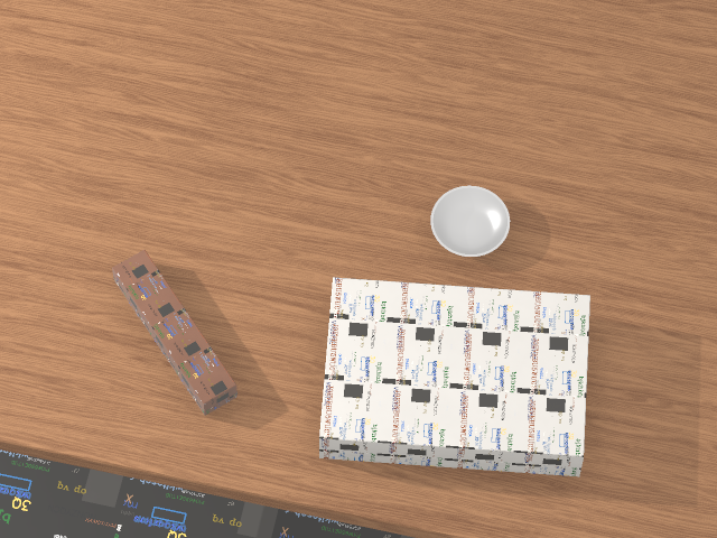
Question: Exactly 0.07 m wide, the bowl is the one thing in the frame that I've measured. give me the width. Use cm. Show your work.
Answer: Actual span ≈ 7.0 cm (given)
So the width is 7.0 cm.
